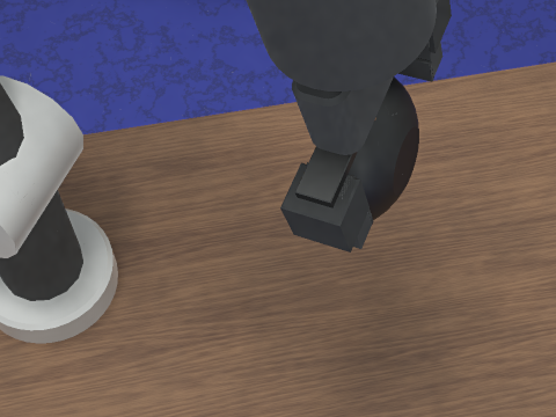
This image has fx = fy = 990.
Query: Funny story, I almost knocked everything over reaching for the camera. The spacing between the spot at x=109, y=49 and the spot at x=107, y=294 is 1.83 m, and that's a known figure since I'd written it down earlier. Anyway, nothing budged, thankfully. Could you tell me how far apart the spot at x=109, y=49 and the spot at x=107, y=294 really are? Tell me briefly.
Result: It's 1.83 m.
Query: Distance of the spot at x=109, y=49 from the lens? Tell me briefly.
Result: The camera is 2.824 m from the spot at x=109, y=49.
